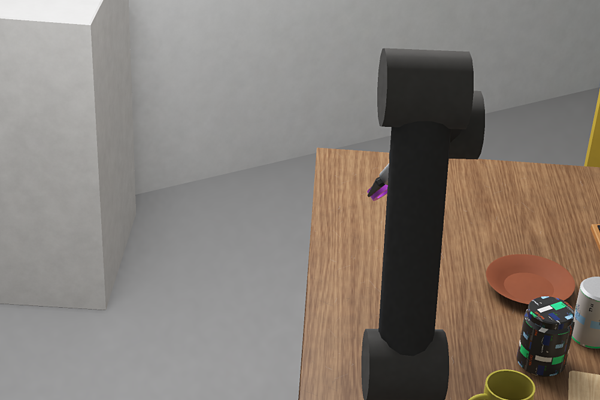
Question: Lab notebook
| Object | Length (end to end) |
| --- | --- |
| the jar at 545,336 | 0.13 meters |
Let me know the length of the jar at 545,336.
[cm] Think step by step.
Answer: Actual span ≈ 13.0 cm, as given
So the length is 13.0 cm.
